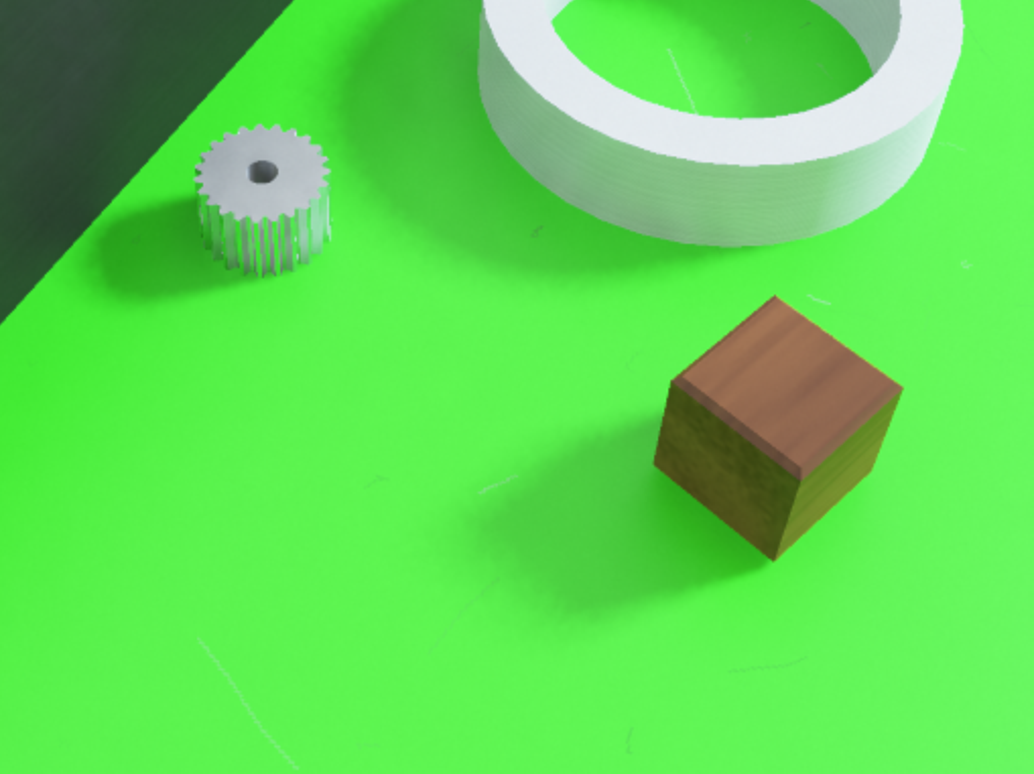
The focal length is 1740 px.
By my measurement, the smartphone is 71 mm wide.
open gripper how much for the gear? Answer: 26 mm
